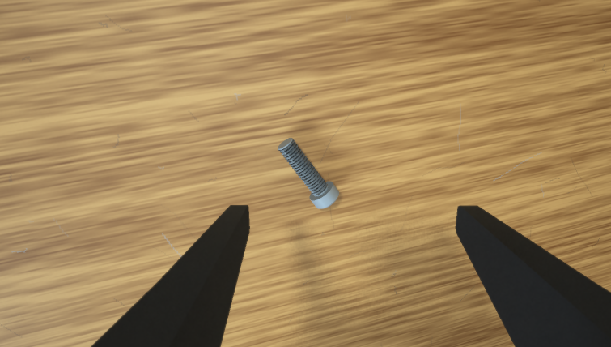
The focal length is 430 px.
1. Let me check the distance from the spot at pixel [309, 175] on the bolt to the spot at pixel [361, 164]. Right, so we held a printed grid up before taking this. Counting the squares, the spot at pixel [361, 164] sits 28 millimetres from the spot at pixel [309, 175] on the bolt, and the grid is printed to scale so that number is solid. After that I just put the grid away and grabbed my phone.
28 millimetres
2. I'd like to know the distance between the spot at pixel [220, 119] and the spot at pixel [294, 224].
approx. 57 millimetres
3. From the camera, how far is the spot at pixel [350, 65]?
approx. 179 millimetres
